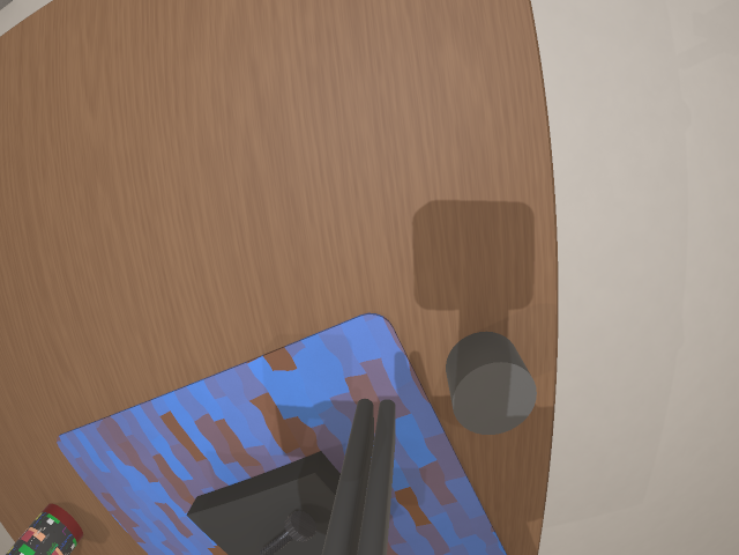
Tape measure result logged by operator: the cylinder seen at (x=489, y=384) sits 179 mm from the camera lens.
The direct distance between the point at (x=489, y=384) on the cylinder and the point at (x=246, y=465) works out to 168 mm.
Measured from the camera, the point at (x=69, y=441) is 263 mm away.
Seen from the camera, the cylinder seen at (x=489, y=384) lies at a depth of 179 mm.
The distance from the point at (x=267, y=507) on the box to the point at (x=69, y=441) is 187 mm.
